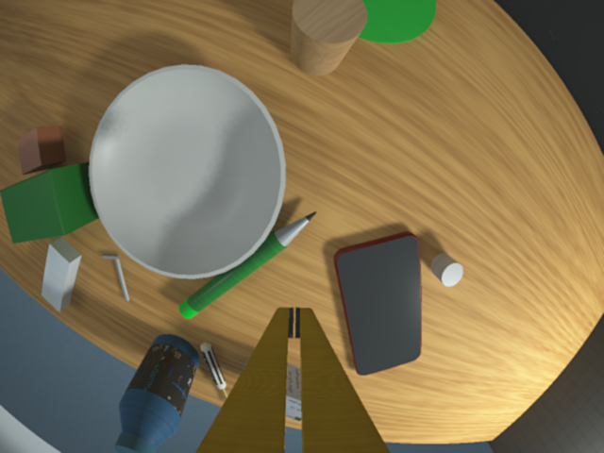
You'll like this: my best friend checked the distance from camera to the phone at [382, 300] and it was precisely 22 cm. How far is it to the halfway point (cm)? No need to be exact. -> 11 cm
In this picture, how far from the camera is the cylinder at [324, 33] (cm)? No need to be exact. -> 11 cm
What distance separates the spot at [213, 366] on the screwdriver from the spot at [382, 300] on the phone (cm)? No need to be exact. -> 17 cm
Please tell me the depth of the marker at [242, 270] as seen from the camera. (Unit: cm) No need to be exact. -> 20 cm
